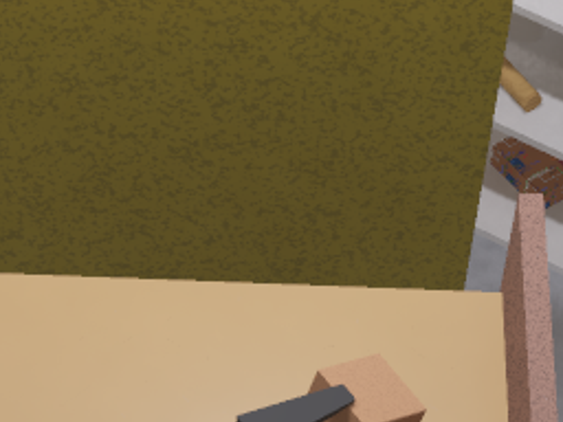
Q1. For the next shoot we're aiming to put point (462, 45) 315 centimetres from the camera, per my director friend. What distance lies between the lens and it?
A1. 233 centimetres

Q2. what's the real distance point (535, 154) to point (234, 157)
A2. 73 centimetres

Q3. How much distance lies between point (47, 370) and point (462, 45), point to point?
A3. 50 centimetres

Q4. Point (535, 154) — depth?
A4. 310 centimetres

